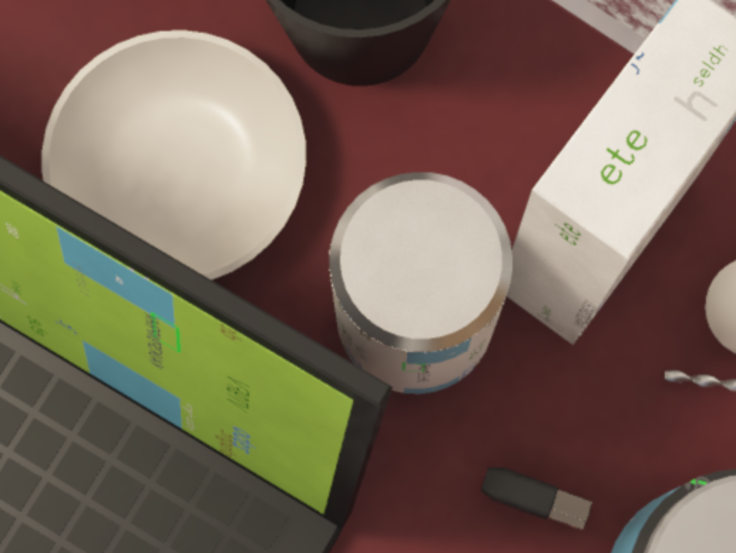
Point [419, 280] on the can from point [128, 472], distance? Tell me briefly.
Roughly 171 millimetres in a straight line.

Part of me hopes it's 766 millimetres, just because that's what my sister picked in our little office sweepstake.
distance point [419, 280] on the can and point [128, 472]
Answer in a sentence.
I'd say 171 millimetres.

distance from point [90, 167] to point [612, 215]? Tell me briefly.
Somewhere around 269 millimetres.

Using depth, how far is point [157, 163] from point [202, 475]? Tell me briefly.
About 136 millimetres.

